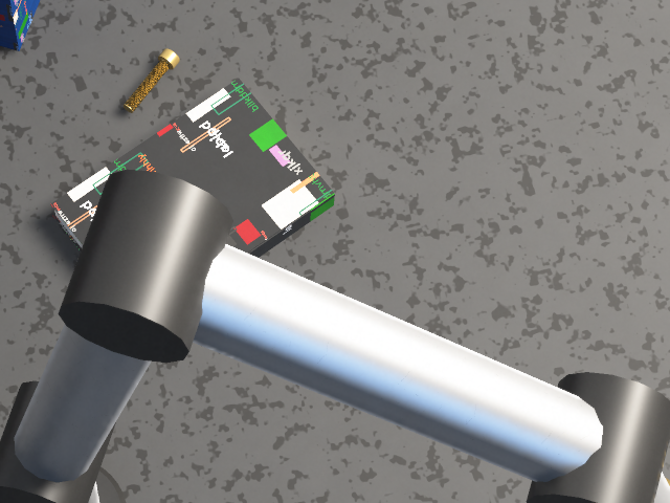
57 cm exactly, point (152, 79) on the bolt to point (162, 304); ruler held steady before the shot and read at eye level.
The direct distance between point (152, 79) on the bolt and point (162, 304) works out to 57 cm.
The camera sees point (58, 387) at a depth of 108.6 cm.
